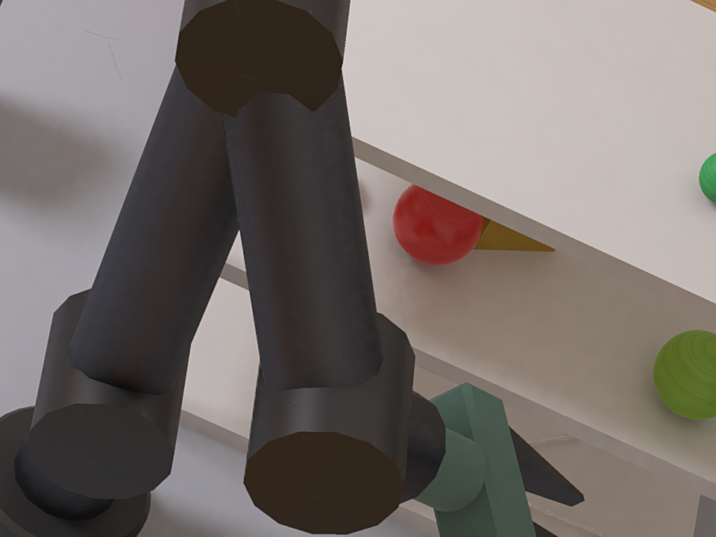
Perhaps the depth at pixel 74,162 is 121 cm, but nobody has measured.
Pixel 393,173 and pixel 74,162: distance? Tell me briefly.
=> I'd say 39 cm.
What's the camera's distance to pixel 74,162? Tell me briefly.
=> Pixel 74,162 sits about 228 cm away.
